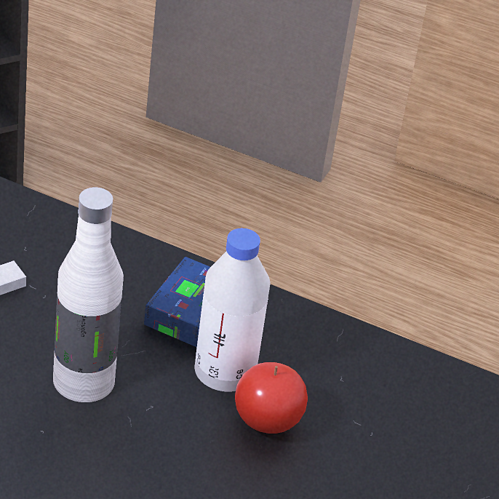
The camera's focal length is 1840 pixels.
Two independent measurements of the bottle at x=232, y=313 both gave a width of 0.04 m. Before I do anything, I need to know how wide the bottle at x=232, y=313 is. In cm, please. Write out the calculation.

Actual span = 4.0 cm (as stated)
There's nothing to calculate: the width is 4.0 cm.
